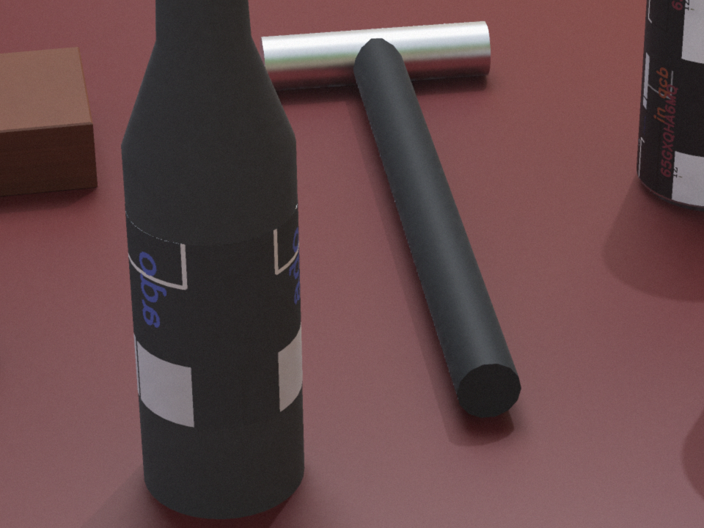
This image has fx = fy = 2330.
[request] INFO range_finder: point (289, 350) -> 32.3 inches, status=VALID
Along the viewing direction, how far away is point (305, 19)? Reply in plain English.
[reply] Point (305, 19) is at a depth of 47.4 inches.
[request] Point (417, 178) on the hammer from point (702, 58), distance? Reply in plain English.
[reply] The Euclidean distance from point (417, 178) on the hammer to point (702, 58) measures 5.2 inches.
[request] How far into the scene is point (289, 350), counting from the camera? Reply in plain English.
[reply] Seen from the camera, point (289, 350) lies at a depth of 32.3 inches.
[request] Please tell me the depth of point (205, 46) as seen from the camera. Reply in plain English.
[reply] Measured from the camera, point (205, 46) is 29.9 inches away.
